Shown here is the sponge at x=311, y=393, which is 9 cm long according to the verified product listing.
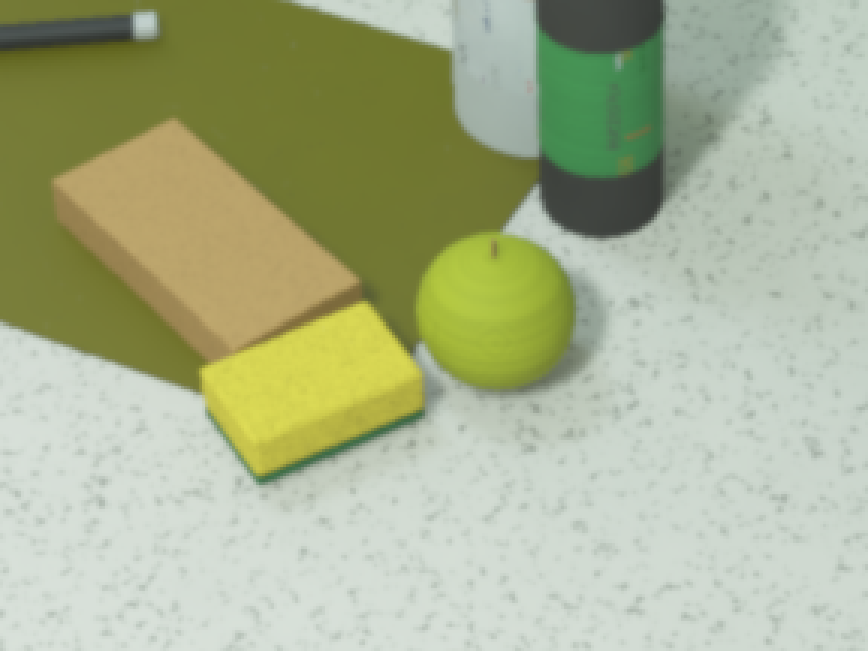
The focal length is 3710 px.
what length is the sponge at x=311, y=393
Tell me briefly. 9 cm end to end.
